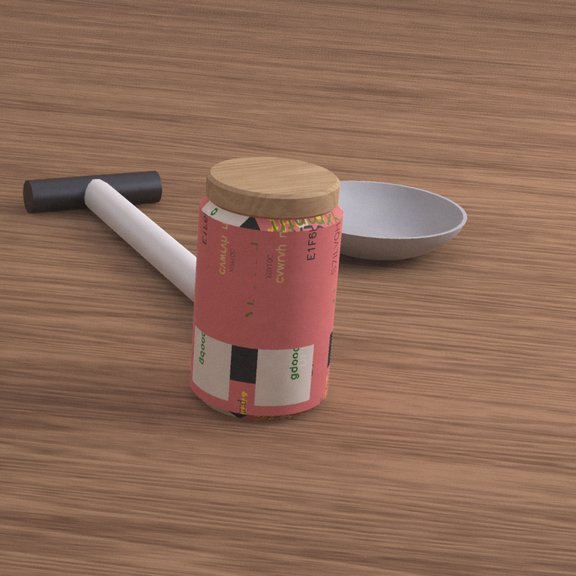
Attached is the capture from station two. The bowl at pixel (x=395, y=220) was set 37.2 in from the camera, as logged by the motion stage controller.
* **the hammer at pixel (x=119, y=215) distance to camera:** 34.8 in.
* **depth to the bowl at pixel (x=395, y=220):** 37.2 in.
